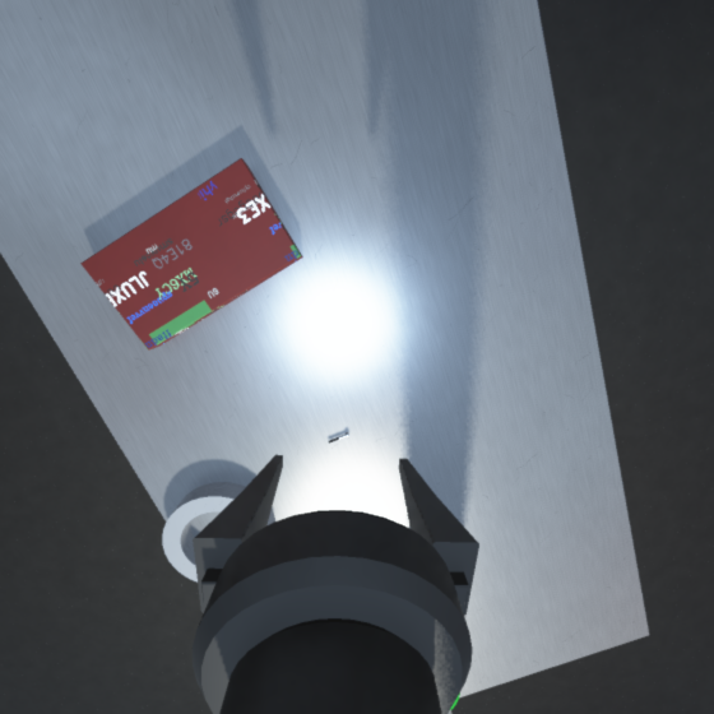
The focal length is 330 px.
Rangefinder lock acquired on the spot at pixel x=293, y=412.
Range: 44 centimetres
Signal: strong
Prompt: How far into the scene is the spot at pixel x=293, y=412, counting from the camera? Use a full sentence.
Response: The depth of the spot at pixel x=293, y=412 is 44 centimetres.

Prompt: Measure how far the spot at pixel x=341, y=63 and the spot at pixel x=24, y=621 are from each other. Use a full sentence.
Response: In the real scene, the spot at pixel x=341, y=63 and the spot at pixel x=24, y=621 are separated by 268.5 centimetres, point to point.

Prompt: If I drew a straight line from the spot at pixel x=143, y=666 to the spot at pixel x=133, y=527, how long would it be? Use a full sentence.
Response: The vector from the spot at pixel x=143, y=666 to the spot at pixel x=133, y=527 has a length of 88.8 centimetres.

